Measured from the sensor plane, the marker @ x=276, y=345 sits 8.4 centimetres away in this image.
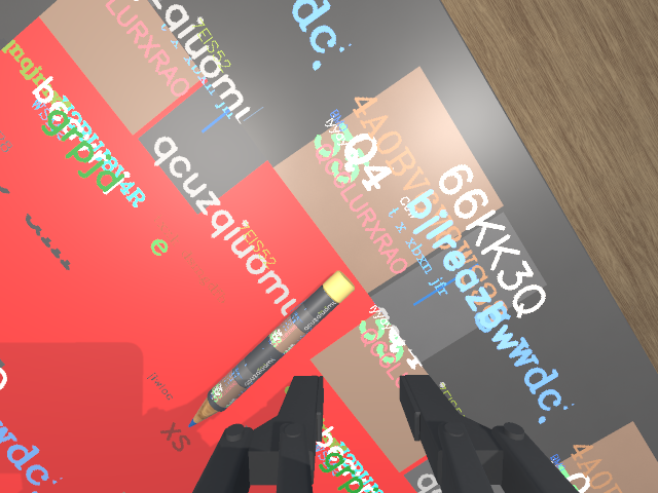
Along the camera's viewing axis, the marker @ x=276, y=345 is 8.4 centimetres out.
